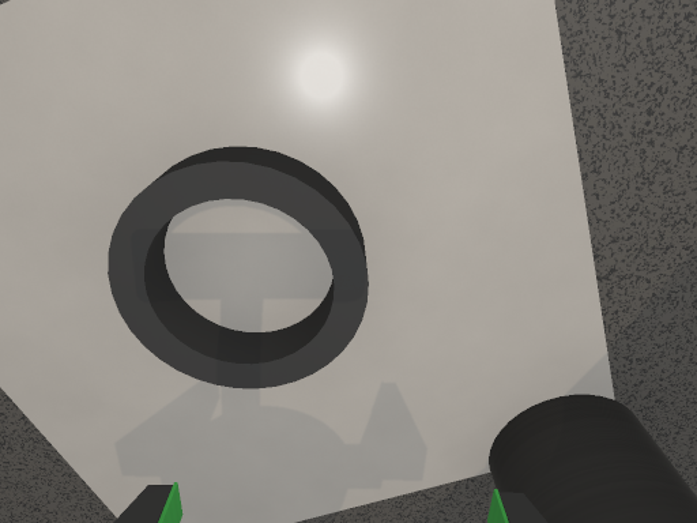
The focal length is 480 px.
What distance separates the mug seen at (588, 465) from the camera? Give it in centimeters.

21.4

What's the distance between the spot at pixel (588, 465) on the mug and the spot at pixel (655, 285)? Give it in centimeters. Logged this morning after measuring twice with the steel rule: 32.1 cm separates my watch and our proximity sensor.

8.9

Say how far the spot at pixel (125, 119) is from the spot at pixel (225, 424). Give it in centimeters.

16.1

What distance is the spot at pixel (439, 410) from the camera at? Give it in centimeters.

25.5

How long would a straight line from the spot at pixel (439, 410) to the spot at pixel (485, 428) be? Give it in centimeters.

3

